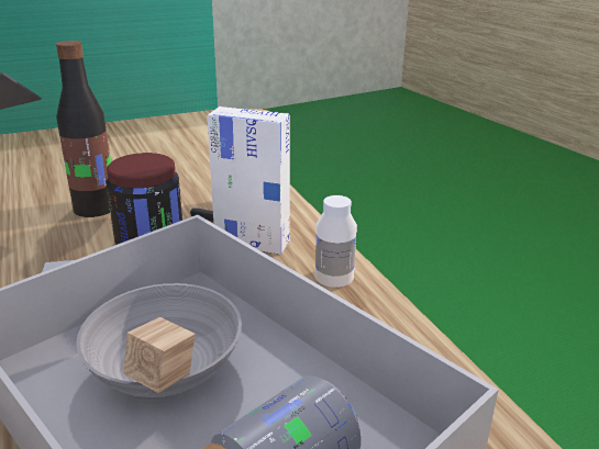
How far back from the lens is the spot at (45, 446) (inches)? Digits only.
16
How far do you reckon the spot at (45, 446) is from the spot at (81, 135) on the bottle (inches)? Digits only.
18.6
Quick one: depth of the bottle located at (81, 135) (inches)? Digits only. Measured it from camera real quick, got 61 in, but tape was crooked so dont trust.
30.8
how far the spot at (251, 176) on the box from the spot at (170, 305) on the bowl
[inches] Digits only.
7.5
